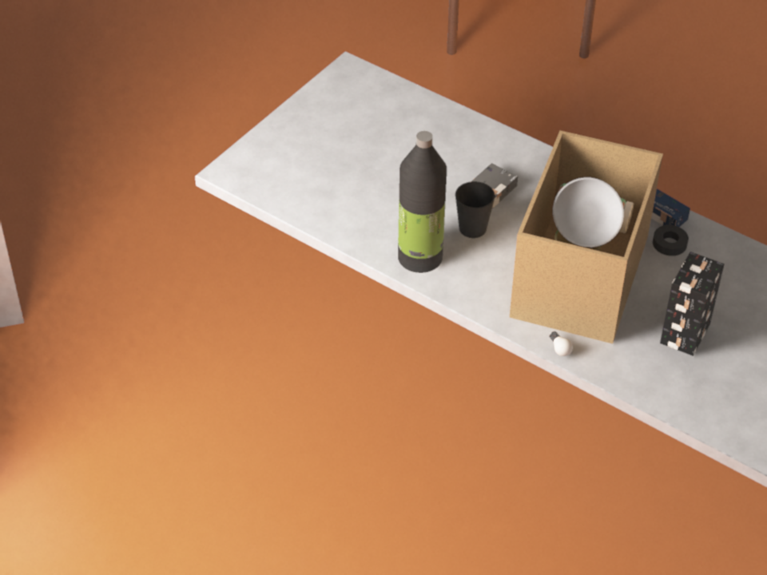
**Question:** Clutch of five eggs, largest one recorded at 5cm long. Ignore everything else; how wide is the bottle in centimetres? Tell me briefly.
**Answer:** The width across the bottle works out to 9cm.

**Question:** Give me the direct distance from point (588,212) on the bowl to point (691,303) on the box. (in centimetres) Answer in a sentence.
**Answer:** The straight-line distance between point (588,212) on the bowl and point (691,303) on the box is 27cm.

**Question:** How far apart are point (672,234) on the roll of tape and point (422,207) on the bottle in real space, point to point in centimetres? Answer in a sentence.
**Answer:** Between point (672,234) on the roll of tape and point (422,207) on the bottle, the distance is 54cm.

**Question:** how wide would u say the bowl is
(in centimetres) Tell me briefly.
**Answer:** The true width of the bowl is 13cm.

